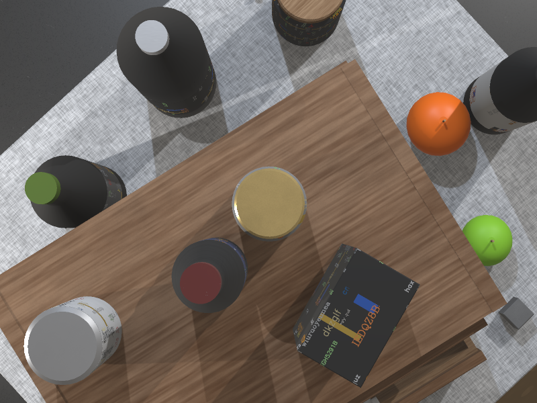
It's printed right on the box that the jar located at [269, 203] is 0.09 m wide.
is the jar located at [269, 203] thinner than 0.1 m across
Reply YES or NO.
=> YES
